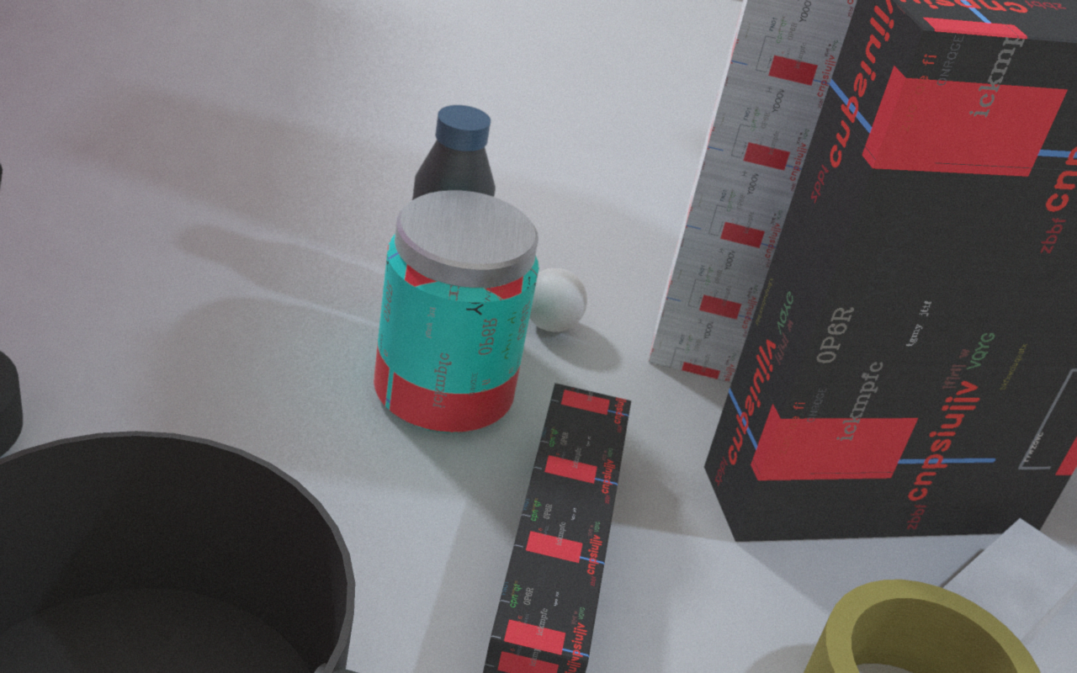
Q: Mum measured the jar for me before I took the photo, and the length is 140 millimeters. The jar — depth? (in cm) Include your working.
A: Physical span = 14.0 cm (as stated)
Edges: (430, 430), (475, 193)
Apparent span = √((475 − 430)² + (430 − 193)²) = 241 px
Focal length ≈ 1230 px
Depth = focal length × physical span ÷ apparent span = 1230 × 14.0 ÷ 241 = 71.5 cm
